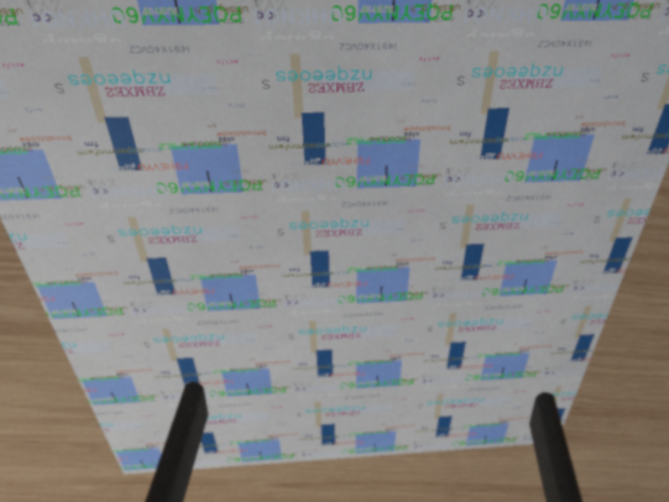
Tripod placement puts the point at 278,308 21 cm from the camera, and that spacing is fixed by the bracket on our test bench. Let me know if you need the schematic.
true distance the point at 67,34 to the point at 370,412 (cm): 17
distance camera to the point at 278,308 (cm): 21
